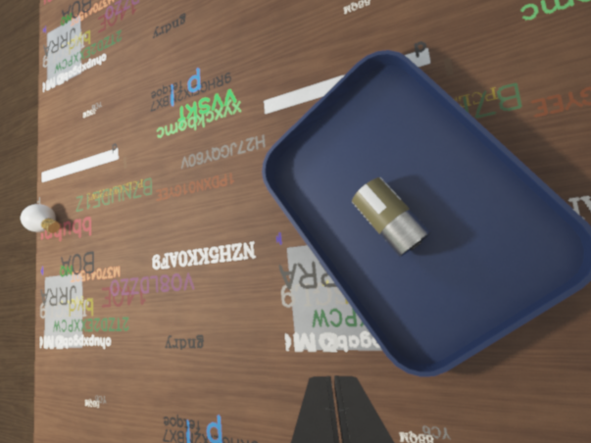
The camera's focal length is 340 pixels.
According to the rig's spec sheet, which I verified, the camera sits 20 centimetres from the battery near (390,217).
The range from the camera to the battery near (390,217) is 20 centimetres.
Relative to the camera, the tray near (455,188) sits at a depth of 20.9 centimetres.
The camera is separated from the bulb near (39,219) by 35 centimetres.
